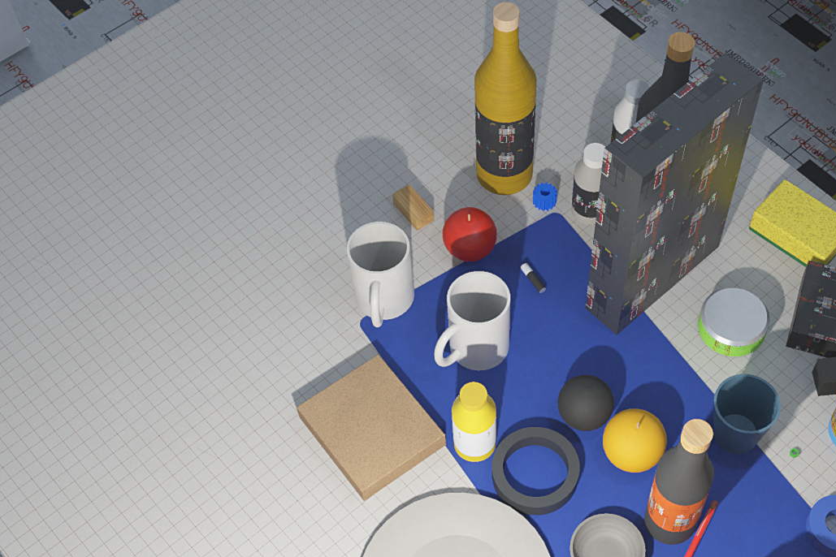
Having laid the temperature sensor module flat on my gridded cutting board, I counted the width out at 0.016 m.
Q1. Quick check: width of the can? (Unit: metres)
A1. 0.08

